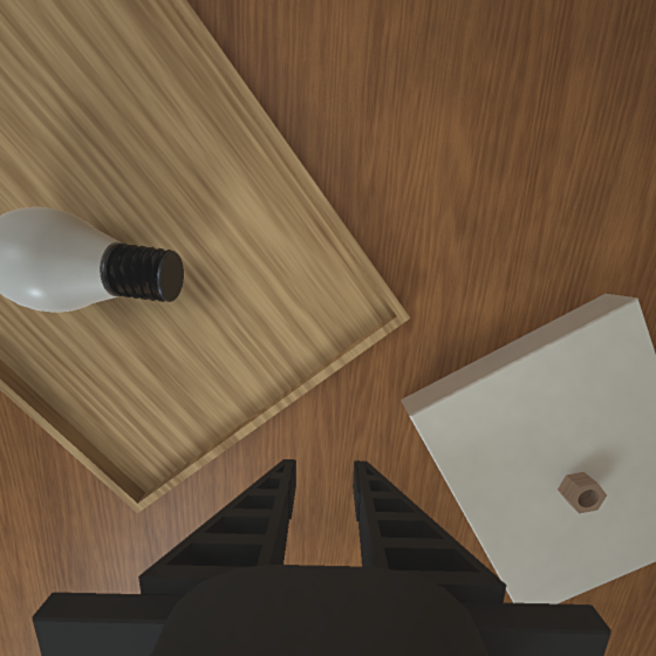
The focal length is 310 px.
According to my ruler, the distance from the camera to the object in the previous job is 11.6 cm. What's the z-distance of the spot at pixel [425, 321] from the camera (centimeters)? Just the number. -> 18.7
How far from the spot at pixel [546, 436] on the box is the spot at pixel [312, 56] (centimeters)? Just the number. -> 24.4
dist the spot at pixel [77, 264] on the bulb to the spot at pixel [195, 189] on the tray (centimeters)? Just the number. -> 6.7
